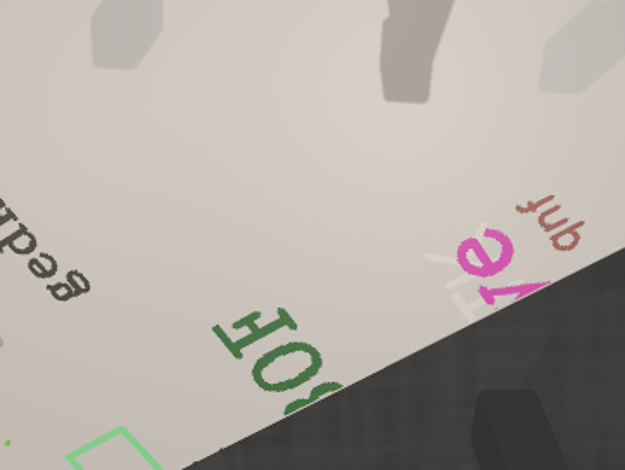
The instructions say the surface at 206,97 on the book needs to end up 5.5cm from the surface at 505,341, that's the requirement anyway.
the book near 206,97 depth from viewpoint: 16.8cm
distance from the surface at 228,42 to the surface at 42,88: 3.3cm
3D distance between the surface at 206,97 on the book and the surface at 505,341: 8.4cm
